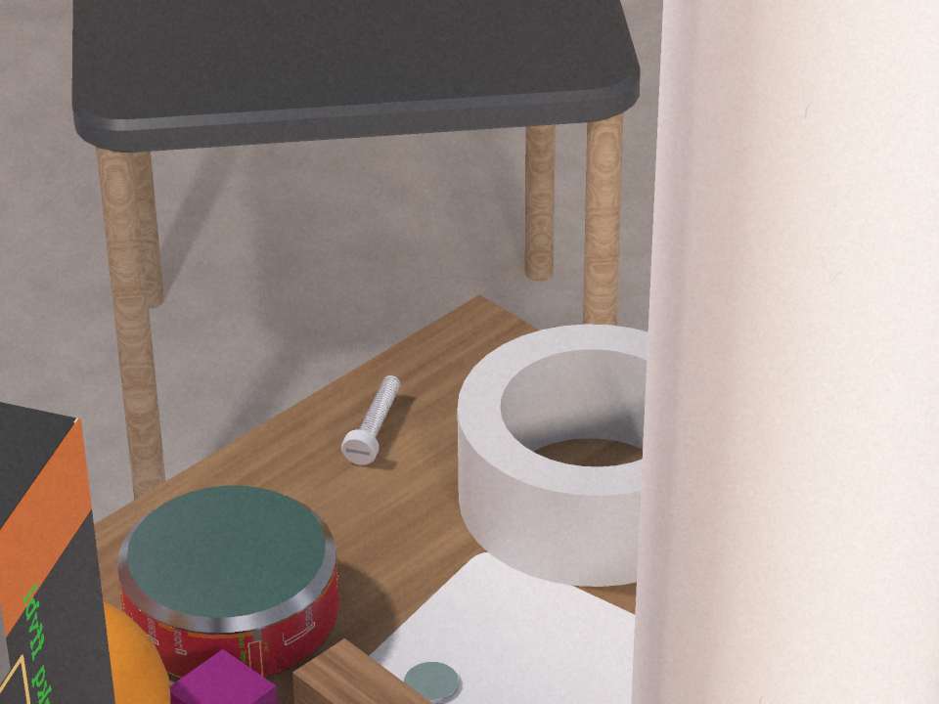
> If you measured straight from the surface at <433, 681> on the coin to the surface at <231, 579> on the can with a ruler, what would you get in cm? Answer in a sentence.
They're about 8.7 cm apart.
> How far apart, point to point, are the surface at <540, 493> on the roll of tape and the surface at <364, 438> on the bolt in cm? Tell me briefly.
Approximately 10.6 cm.
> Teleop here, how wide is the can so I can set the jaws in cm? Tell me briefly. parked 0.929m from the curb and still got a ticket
About 8.4 cm.
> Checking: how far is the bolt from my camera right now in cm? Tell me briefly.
116.1 cm.
